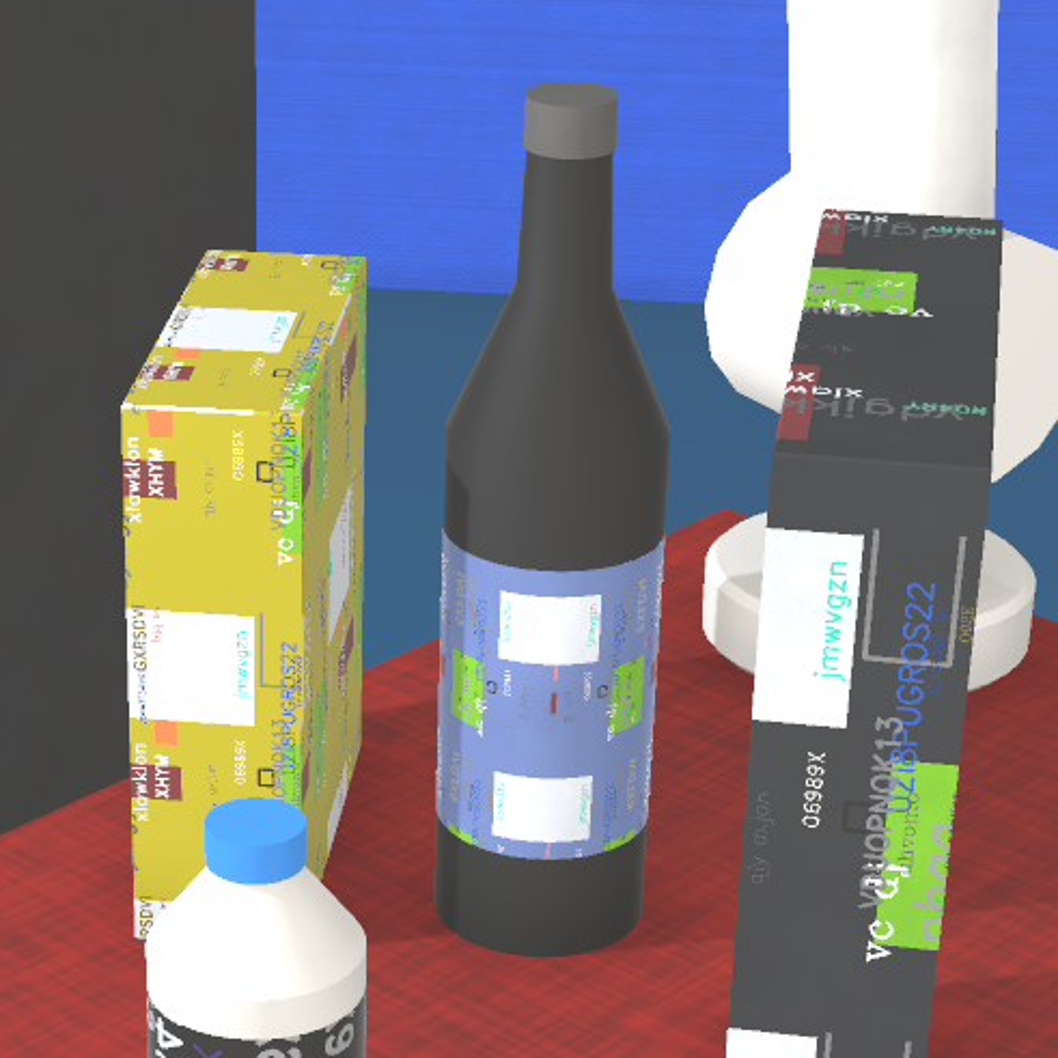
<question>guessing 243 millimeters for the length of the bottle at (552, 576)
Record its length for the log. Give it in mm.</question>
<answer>305</answer>
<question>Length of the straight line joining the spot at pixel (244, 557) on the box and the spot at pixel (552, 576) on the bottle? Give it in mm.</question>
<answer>103</answer>
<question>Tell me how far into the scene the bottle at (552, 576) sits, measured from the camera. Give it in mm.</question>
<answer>1064</answer>
